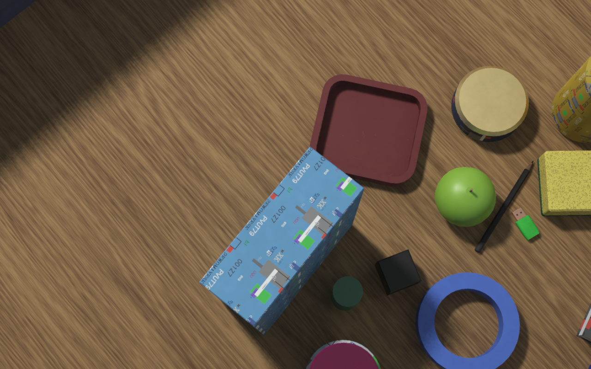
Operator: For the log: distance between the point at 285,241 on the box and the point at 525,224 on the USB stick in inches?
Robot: Roughly 13.4 in
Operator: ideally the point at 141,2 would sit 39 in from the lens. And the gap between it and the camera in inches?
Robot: Roughly 42.2 in
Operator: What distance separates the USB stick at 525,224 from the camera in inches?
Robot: Roughly 39.5 in
